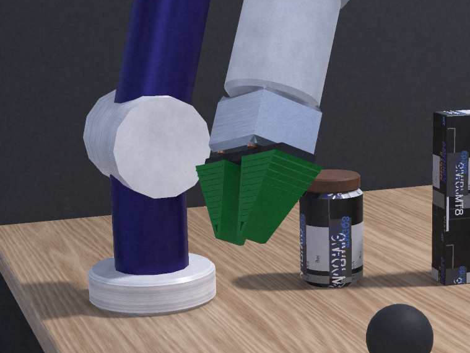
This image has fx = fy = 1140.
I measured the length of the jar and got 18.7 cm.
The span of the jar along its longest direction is 18.7 cm.
